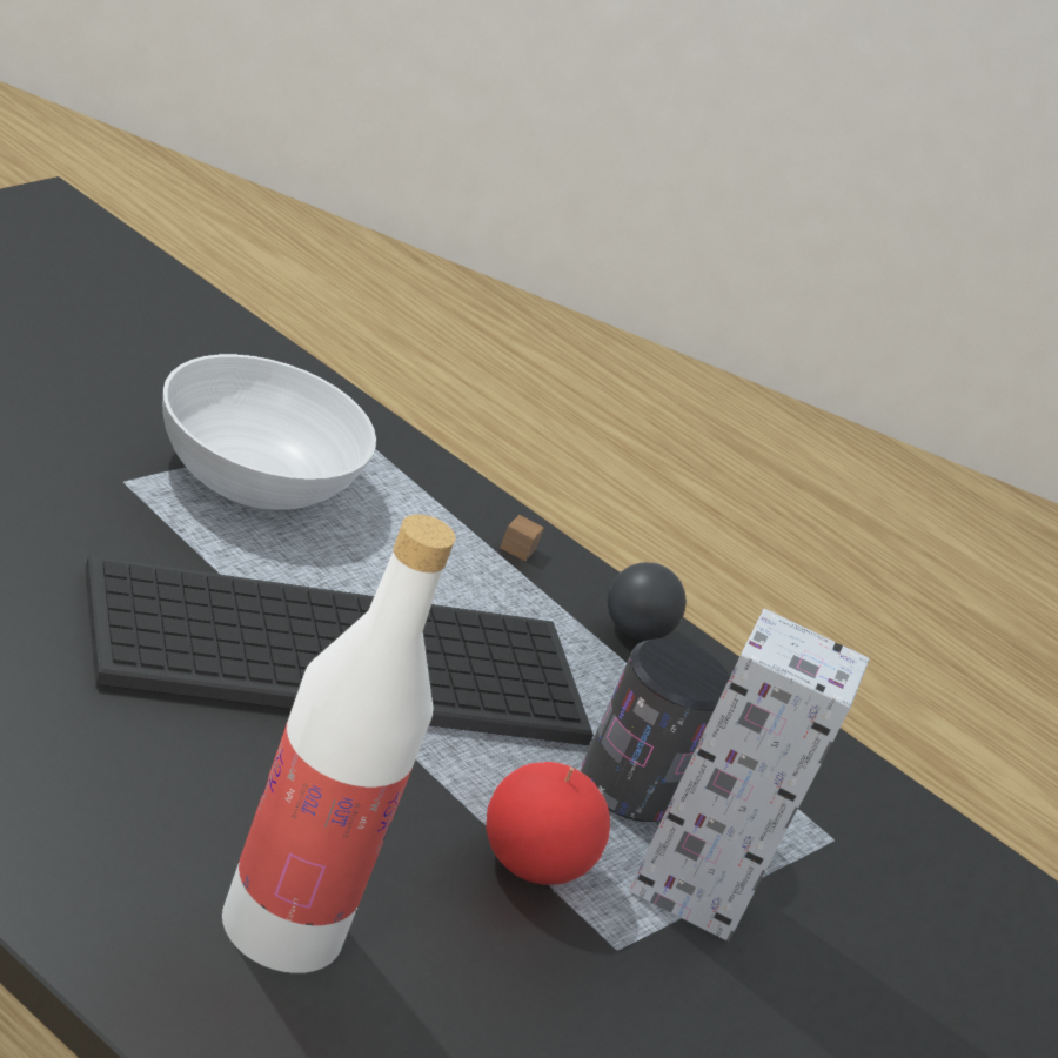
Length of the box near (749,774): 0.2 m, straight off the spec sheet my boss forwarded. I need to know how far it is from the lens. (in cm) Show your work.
Actual span = 20.0 cm, as given
Endpoints: (680, 917), (817, 635)
Span in the image = sqrt((817 - 680)**2 + (917 - 635)**2) = 314 px
Focal length ~ 2270 px
Distance = focal length * actual span / span in the image = 2270 * 20.0 / 314 = 144.6 cm
